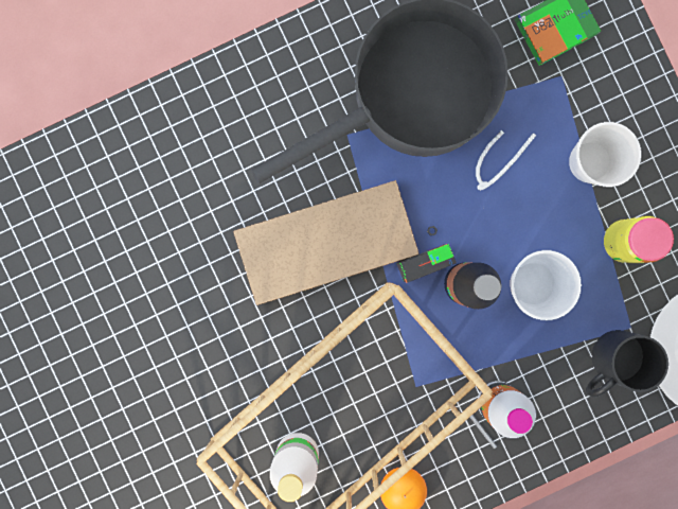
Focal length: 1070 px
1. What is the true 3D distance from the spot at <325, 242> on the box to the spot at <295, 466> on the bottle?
32 centimeters
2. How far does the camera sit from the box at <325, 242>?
148 centimeters
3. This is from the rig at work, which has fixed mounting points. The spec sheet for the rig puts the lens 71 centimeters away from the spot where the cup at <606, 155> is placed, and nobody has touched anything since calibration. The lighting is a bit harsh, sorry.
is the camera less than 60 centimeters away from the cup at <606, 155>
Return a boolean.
false
